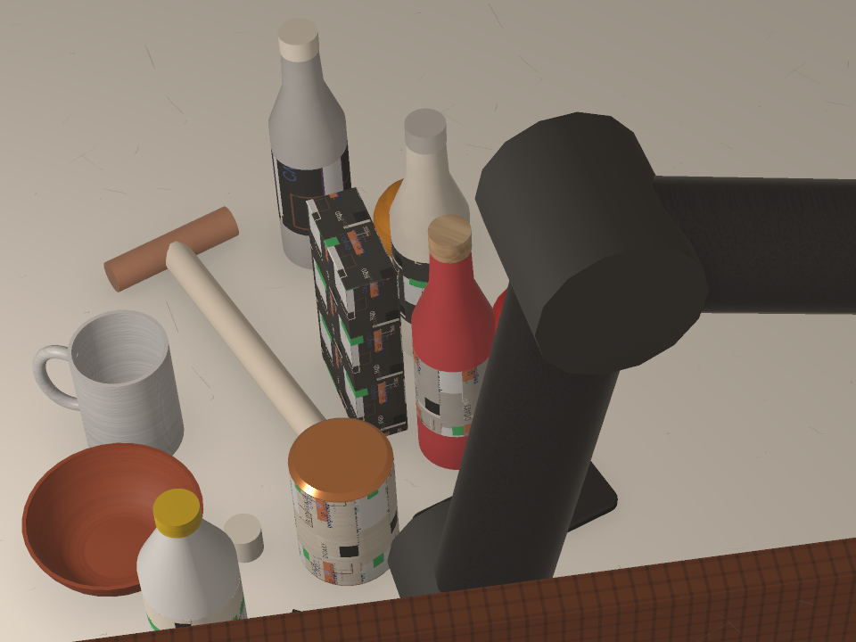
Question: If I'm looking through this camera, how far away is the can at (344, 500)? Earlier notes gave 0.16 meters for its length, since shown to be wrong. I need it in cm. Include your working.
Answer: Physical size ≈ 12.5 cm
Edges: (337, 418), (350, 584)
Size in the image = √((350 - 337)² + (584 - 418)²) = 167 px
Focal length ≈ 2330 px
Depth = focal length · physical size / size in the image = 2330 · 12.5 / 167 = 174.4 cm
